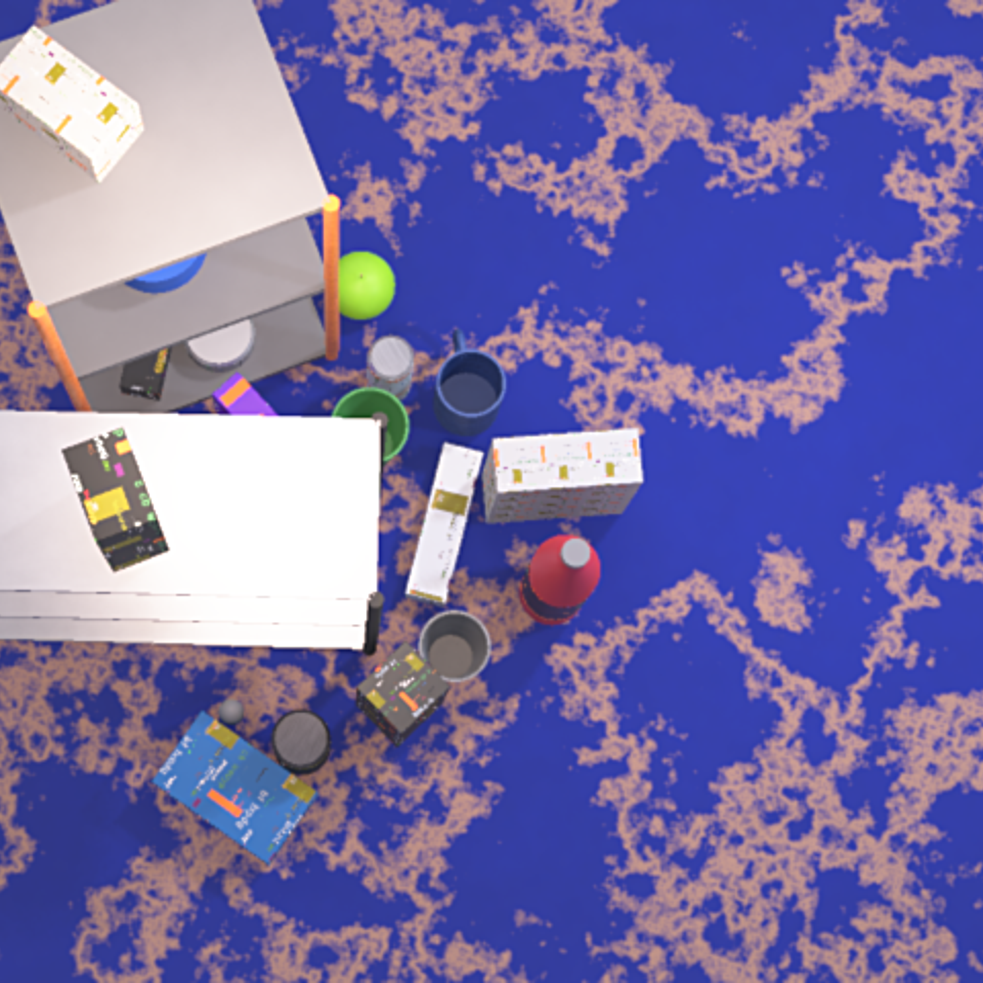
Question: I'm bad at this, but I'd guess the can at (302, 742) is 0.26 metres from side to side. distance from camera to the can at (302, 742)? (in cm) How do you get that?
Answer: Physical span: about 6.2 cm
Edge pixels: (273, 742), (328, 742)
Span in the image = 328 - 273 = 55 px
Focal length: about 2430 px
Distance from the camera = focal length * physical span / span in the image = 2430 * 6.2 / 55 = 273.9 cm
